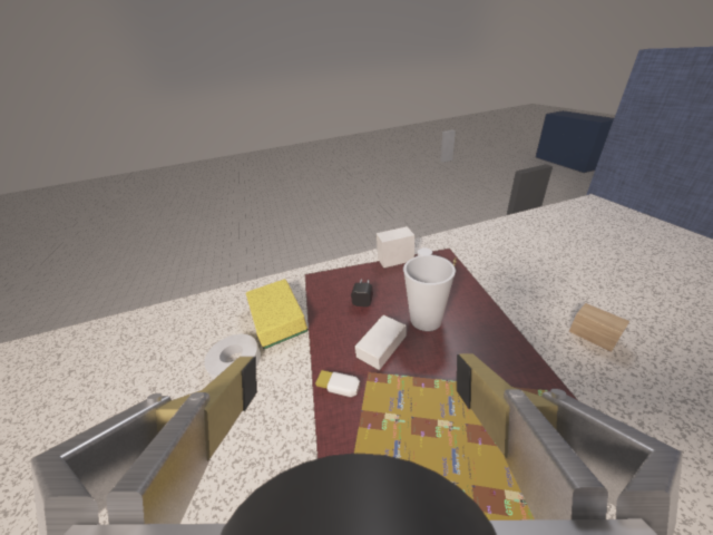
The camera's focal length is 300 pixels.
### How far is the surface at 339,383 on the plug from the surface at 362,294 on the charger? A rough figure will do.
I'd say 15 cm.

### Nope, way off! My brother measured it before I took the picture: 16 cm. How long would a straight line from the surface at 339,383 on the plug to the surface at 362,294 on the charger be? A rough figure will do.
From what you told me, 16 cm.

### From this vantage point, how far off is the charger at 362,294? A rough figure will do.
51 cm.

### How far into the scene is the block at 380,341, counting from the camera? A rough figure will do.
The camera is 43 cm from the block at 380,341.

